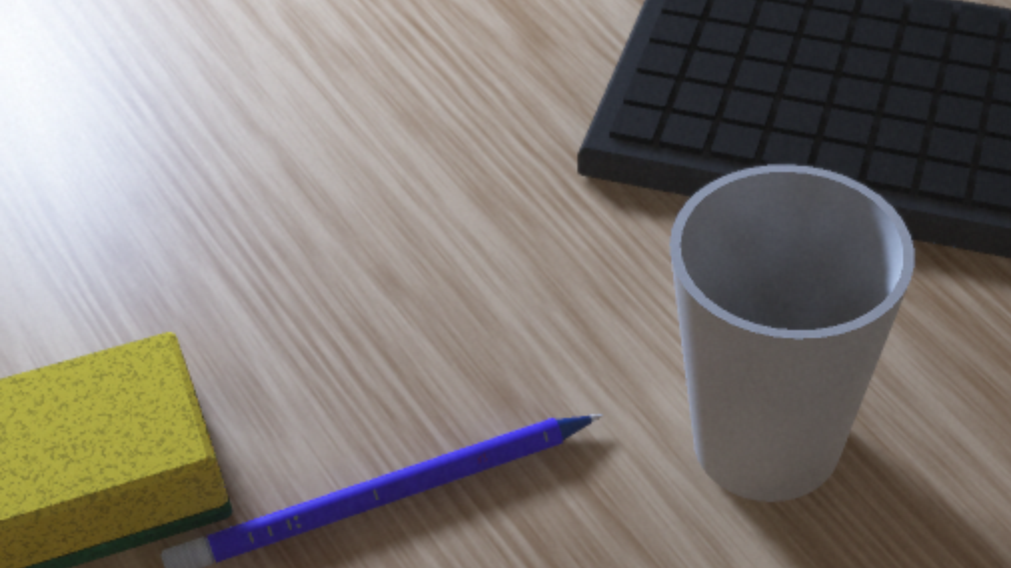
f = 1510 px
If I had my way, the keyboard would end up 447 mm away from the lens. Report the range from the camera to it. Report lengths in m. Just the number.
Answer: 0.557
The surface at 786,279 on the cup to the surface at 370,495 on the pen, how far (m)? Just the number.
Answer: 0.144
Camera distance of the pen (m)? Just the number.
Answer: 0.463
